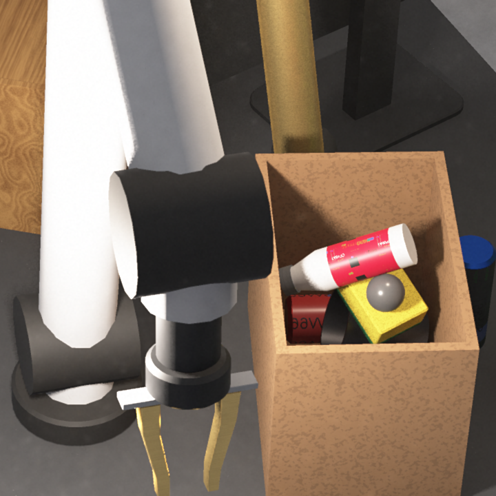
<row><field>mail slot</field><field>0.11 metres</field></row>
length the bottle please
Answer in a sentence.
The true length of the bottle, not its pixel size, is 0.14 metres.
